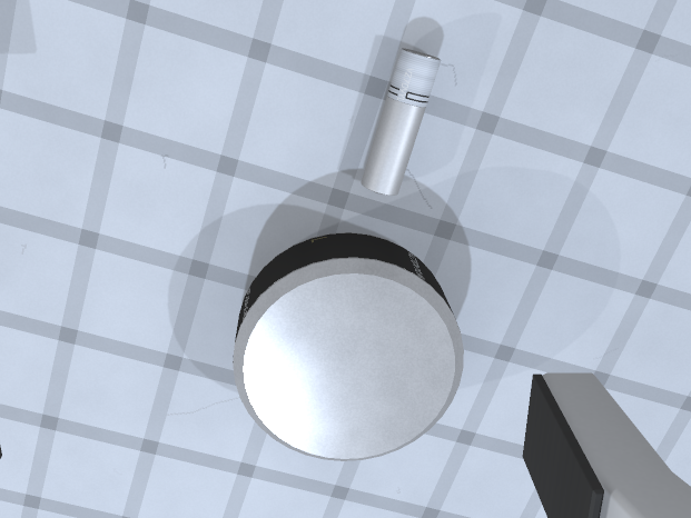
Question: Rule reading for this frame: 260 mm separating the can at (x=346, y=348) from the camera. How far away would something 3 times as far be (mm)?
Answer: 780 mm.

